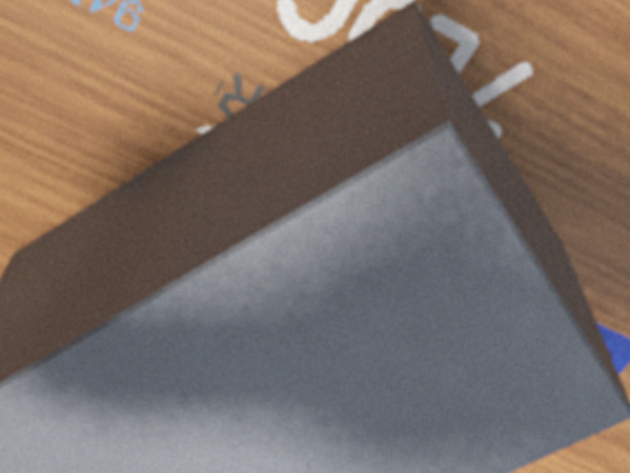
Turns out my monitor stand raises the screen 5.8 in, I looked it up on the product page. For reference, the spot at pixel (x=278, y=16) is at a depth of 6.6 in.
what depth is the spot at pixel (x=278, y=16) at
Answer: 6.6 in
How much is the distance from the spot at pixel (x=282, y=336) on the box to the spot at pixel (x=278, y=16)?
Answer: 2.5 in
